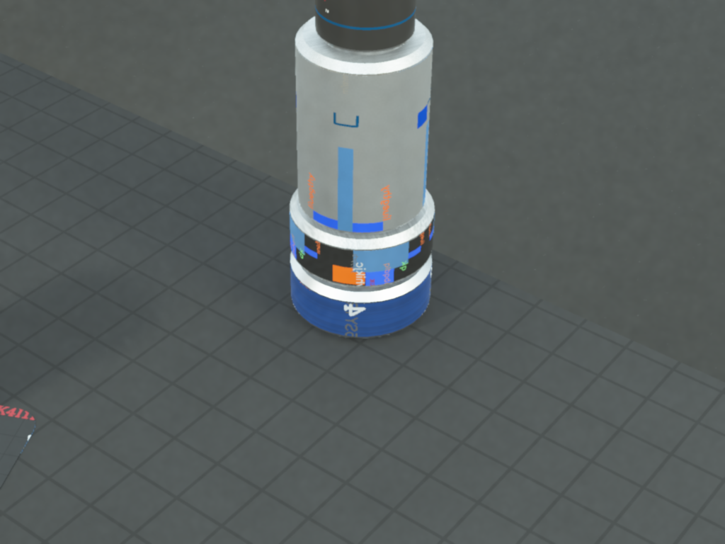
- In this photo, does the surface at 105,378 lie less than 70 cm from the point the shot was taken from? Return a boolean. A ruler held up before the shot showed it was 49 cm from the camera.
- True
